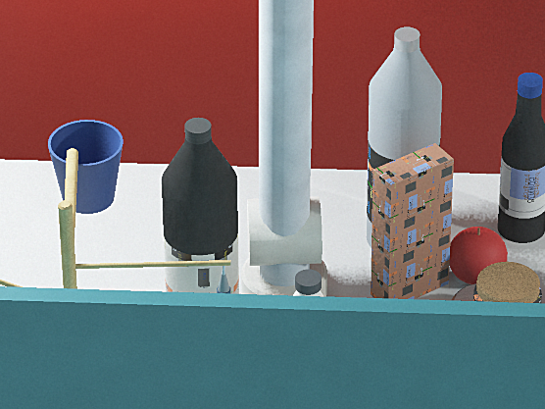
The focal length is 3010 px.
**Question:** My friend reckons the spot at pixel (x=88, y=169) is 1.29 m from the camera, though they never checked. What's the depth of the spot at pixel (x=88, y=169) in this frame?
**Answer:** around 3.41 m

